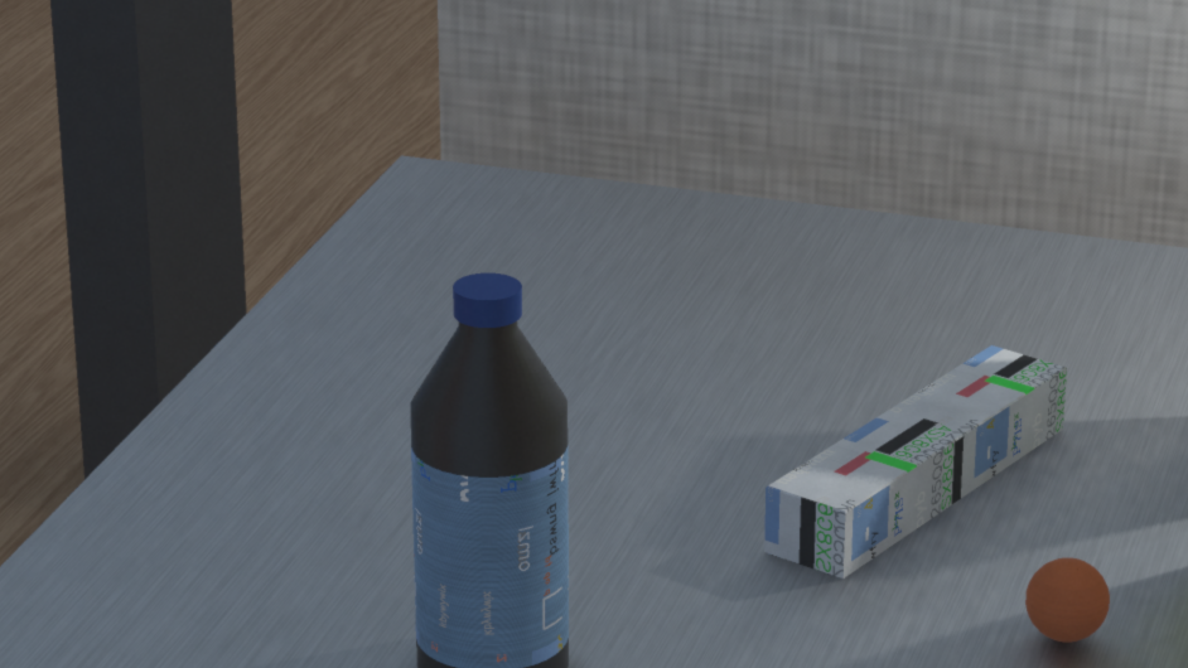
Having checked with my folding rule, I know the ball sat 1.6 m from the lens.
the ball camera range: 1.6 m
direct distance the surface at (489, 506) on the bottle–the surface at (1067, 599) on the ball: 0.27 m
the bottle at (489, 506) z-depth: 1.52 m
